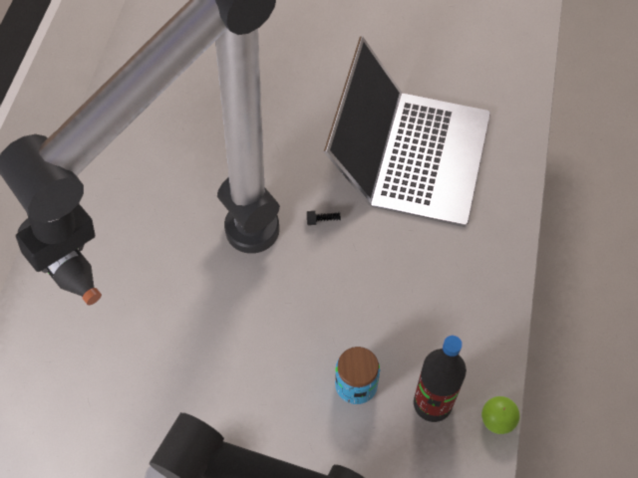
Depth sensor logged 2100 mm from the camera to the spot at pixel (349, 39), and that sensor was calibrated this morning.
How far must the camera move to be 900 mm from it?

1200 mm.

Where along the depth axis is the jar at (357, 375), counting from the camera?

1576 mm.

